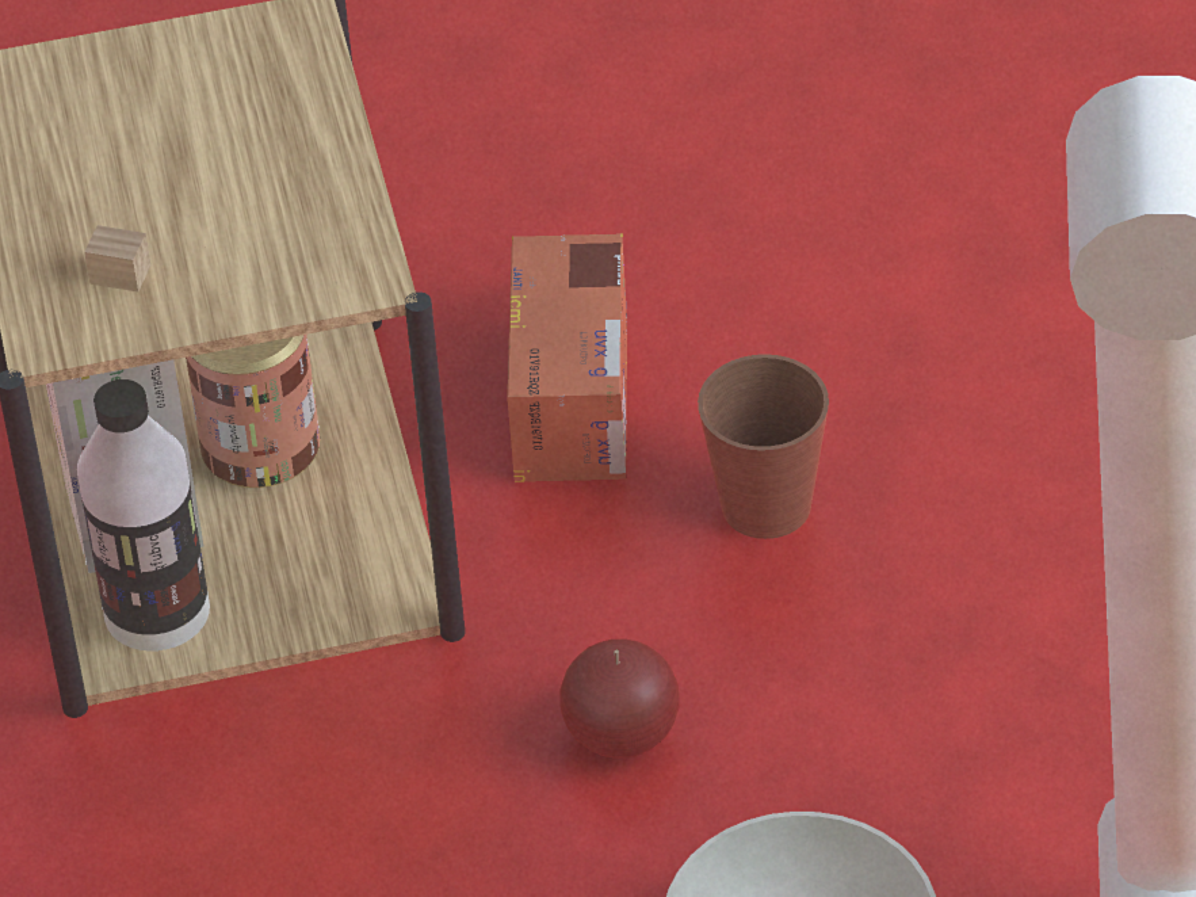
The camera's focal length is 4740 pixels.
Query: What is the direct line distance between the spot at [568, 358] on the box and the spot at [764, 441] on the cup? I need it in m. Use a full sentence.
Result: The distance from the spot at [568, 358] on the box to the spot at [764, 441] on the cup is 0.13 m.
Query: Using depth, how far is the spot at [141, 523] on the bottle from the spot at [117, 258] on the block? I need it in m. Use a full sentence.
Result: Measured point to point, the spot at [141, 523] on the bottle and the spot at [117, 258] on the block are 0.19 m apart.
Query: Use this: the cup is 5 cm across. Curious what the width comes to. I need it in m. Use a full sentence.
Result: The span of the cup from edge to edge is 0.05 m.
